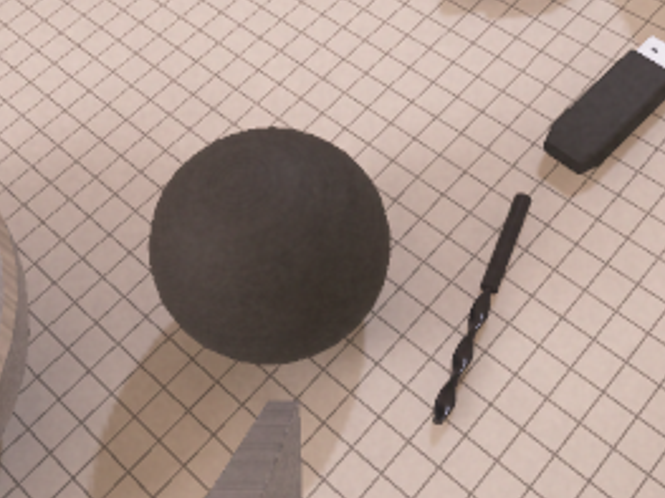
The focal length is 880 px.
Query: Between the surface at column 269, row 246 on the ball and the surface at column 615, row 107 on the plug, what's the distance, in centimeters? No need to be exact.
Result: That's roughly 11cm.
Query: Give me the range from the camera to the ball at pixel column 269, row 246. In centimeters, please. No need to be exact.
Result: Somewhere near 19cm.
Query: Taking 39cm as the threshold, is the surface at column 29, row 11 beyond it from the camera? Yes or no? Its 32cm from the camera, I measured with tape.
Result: no
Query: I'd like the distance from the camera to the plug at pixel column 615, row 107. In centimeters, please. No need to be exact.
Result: 24cm from the camera.
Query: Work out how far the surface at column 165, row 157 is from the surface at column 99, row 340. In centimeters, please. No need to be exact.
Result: Straight line: 6cm.
